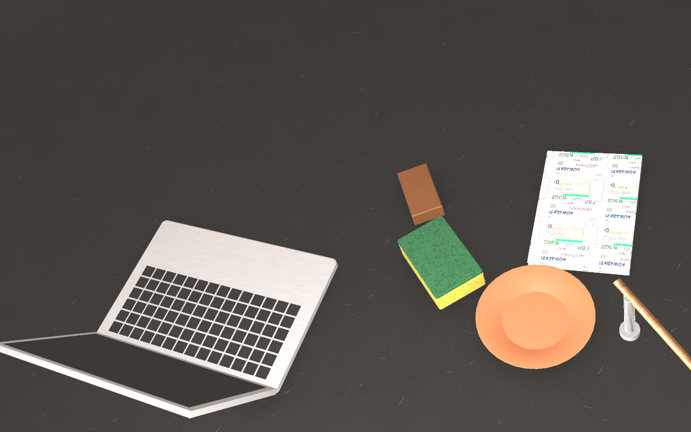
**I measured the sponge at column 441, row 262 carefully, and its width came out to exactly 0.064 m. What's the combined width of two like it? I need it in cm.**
12.8 cm.

